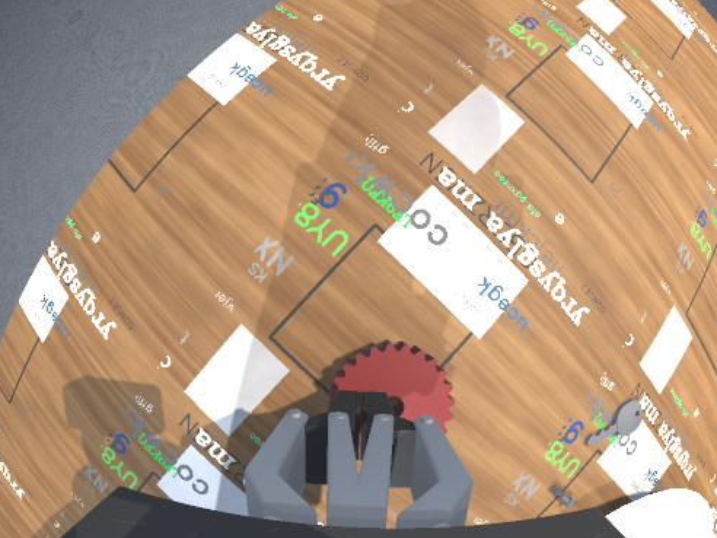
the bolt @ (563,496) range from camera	16.1 cm
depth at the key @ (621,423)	16.6 cm
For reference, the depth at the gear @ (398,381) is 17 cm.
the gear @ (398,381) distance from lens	17 cm
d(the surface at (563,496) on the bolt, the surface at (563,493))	0.2 cm
